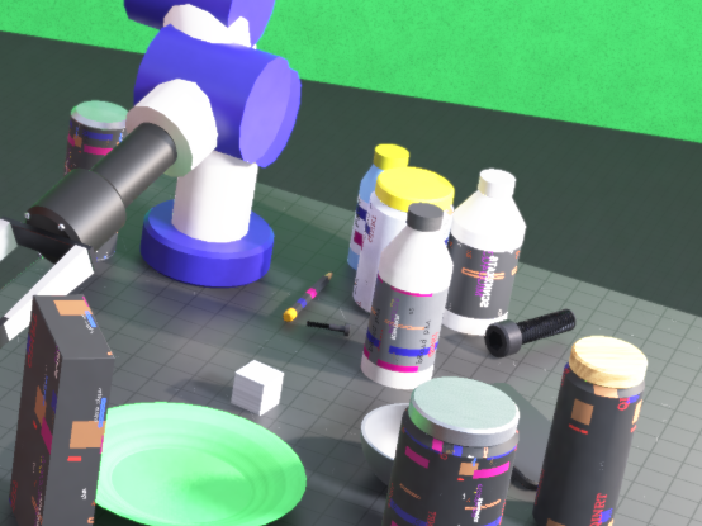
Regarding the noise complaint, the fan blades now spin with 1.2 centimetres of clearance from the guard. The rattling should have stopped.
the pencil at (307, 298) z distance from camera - 234 centimetres.
